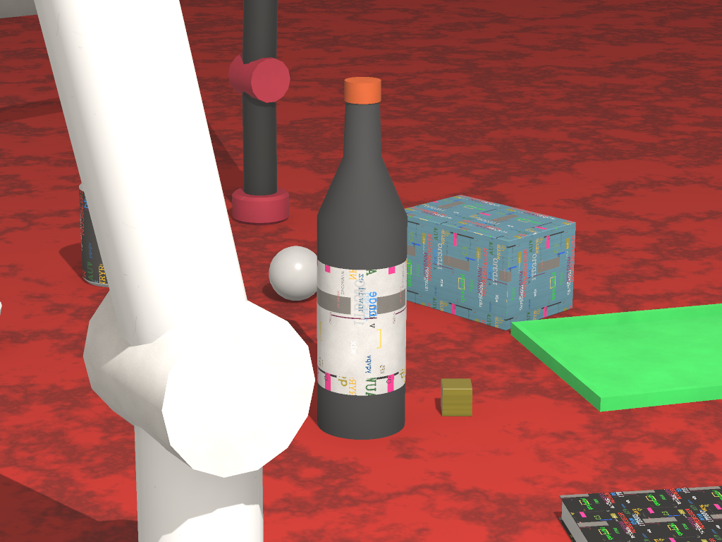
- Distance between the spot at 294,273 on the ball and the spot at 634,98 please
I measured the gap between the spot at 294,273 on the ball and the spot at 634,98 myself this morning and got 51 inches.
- 51 inches
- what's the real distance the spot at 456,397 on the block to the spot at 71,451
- approximately 13.2 inches
